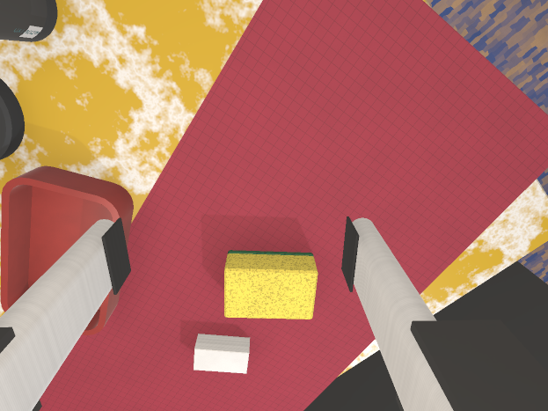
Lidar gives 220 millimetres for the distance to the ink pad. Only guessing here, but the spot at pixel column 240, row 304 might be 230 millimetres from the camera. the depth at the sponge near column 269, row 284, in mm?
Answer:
346 millimetres
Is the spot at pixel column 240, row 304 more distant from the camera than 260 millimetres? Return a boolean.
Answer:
true
